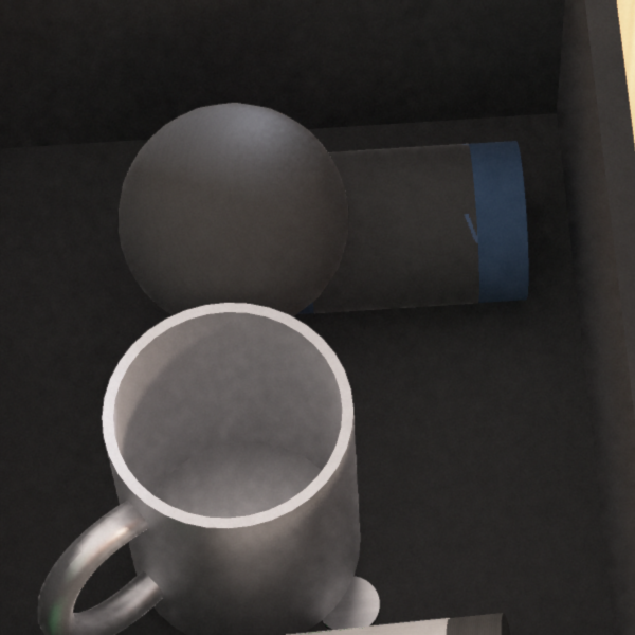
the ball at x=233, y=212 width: 0.066 m
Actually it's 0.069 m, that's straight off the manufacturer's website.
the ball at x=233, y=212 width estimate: 0.069 m
